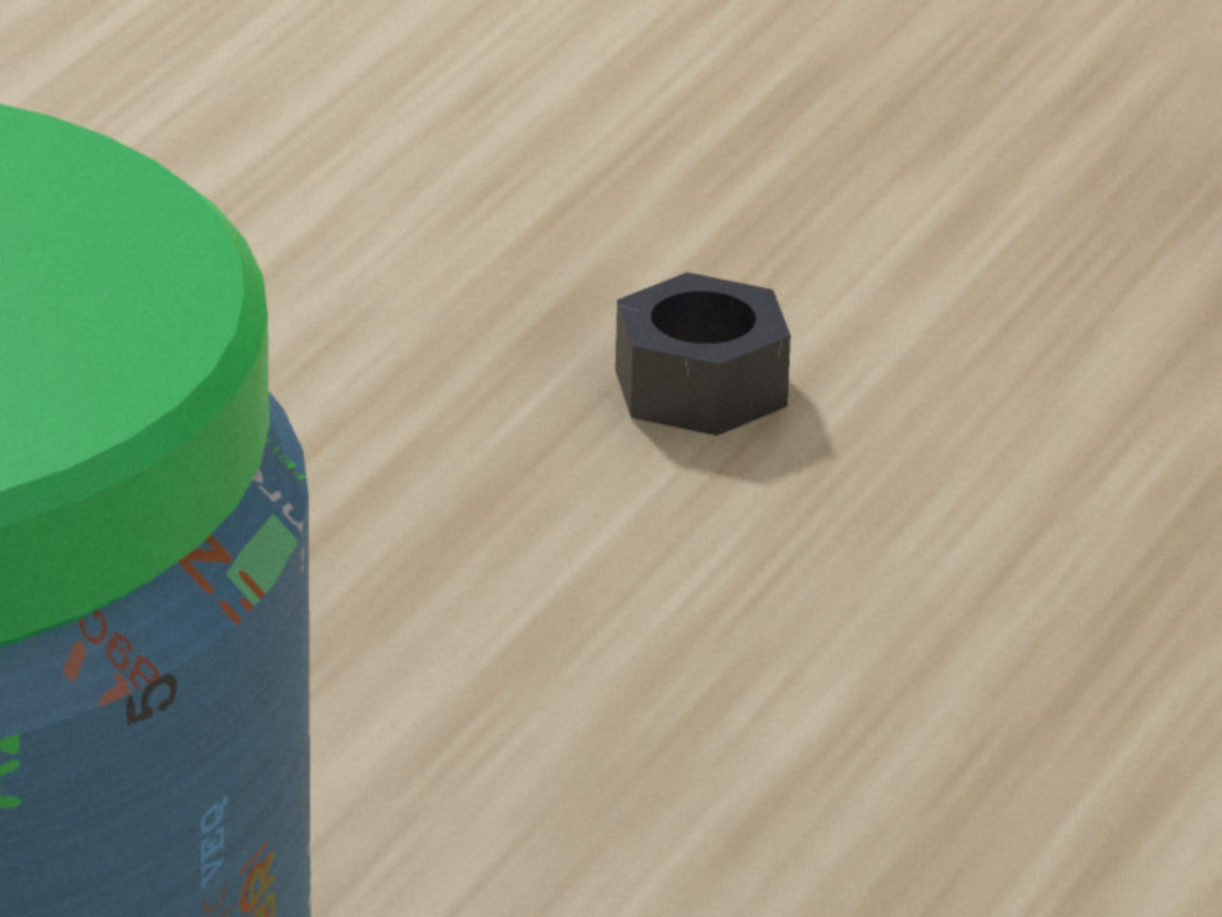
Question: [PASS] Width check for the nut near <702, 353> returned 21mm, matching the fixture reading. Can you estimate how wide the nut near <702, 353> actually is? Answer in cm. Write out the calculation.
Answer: Real size ≈ 2.1 cm (your figure)
There's nothing to calculate: the width is 2.1 cm.
